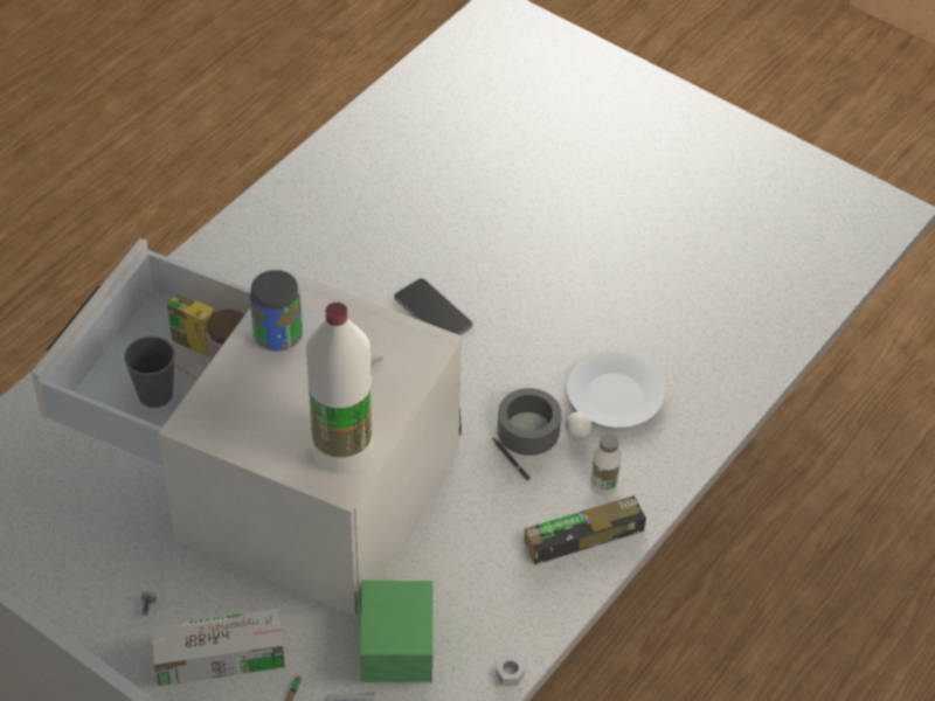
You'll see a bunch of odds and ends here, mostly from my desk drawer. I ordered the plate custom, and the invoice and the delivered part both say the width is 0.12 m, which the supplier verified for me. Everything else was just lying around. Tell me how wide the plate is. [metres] 0.12
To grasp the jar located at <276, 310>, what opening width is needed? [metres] 0.05
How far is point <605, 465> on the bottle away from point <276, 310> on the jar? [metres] 0.43
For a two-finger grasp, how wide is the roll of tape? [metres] 0.07
